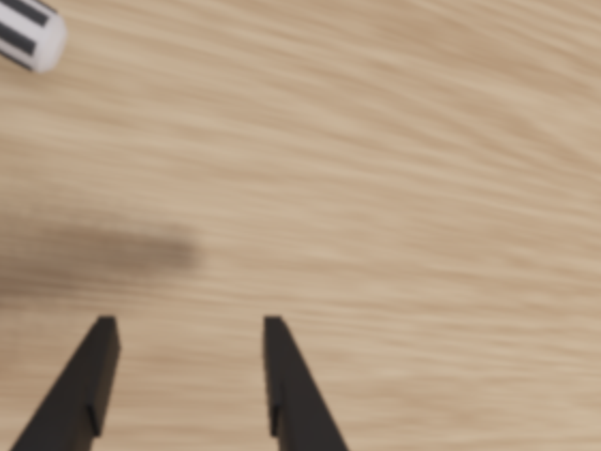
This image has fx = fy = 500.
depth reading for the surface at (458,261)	24.1 cm.
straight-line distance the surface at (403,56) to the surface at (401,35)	0.8 cm.
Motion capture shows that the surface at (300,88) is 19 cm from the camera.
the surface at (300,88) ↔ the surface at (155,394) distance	12.2 cm.
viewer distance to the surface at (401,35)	20.8 cm.
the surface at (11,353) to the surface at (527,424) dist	22.5 cm.
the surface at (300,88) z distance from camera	19 cm.
